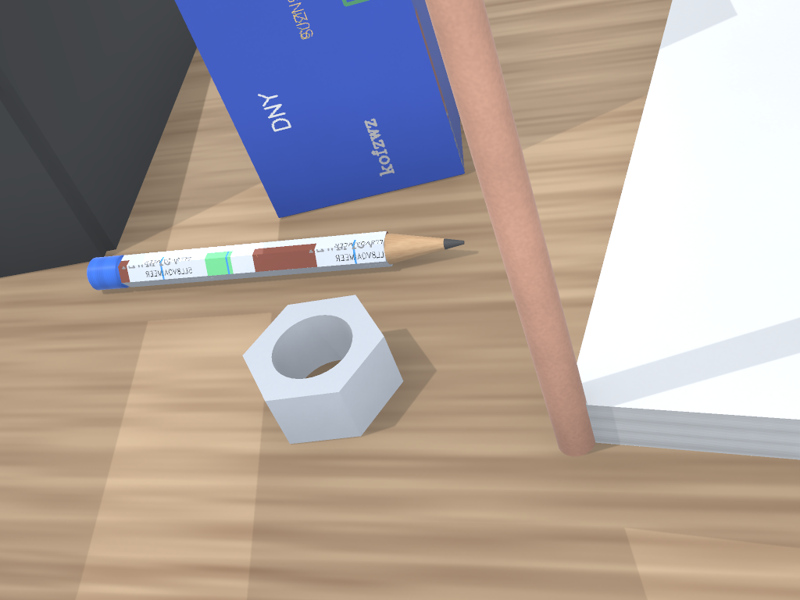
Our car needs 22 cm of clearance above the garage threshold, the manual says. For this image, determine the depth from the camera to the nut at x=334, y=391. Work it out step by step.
Actual size ≈ 3.2 cm
Opposite edges: (265, 399), (384, 340)
Size in the image = √((384 − 265)² + (399 − 340)²) = 133 px
Focal length ≈ 1040 px
Distance from the camera = focal length × actual size / size in the image = 1040 × 3.2 / 133 = 25.0 cm
